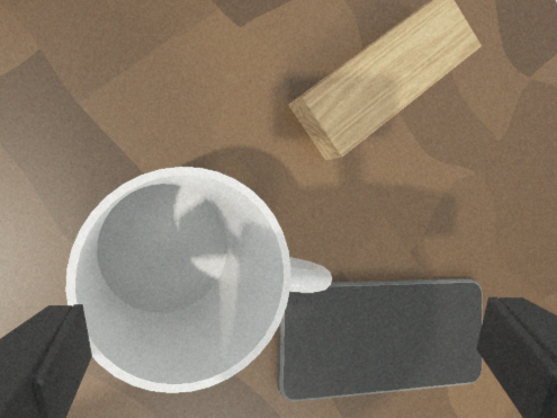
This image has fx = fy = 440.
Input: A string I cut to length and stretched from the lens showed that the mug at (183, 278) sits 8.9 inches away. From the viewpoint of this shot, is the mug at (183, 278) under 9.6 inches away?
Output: Yes.
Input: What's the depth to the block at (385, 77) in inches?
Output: 9.5 inches.
